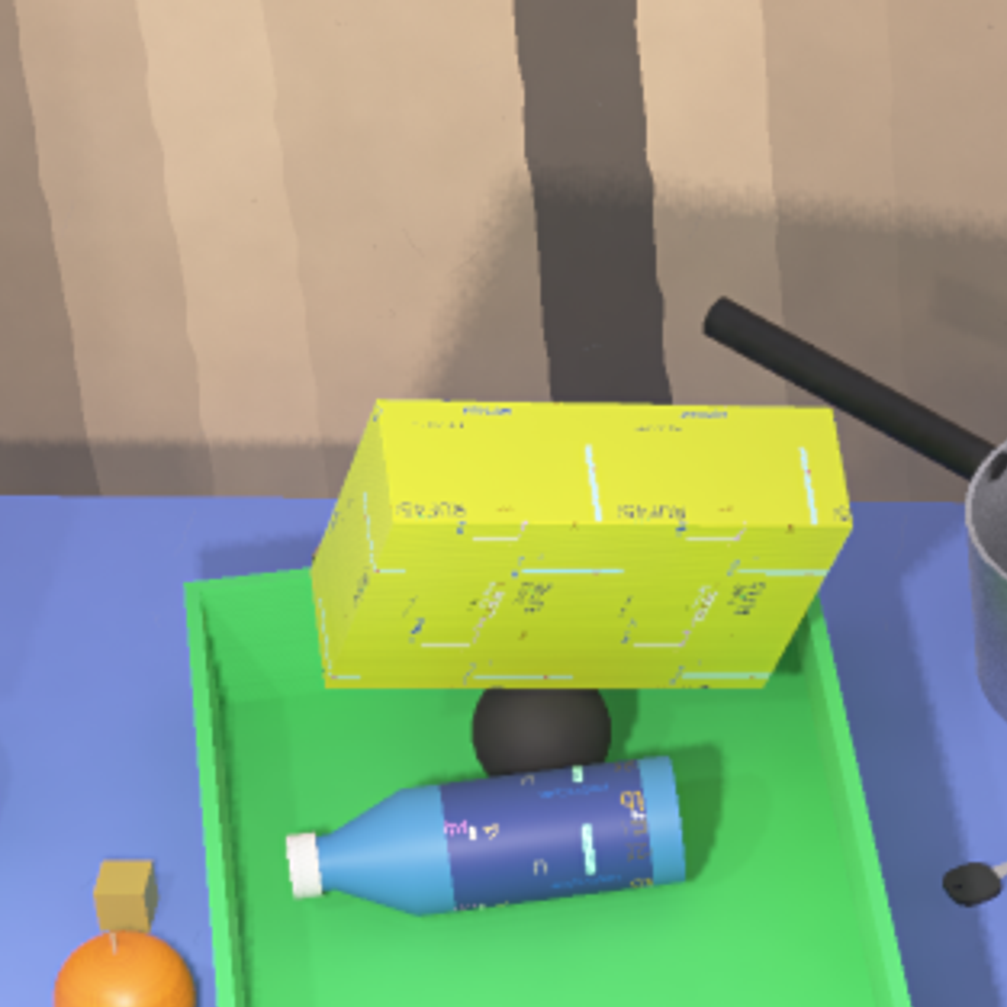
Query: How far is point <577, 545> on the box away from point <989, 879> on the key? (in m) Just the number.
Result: 0.26
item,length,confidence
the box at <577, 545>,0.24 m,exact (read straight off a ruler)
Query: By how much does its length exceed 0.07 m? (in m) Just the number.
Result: 0.17
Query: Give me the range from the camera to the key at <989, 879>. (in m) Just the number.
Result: 2.49
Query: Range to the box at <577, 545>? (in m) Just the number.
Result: 2.37
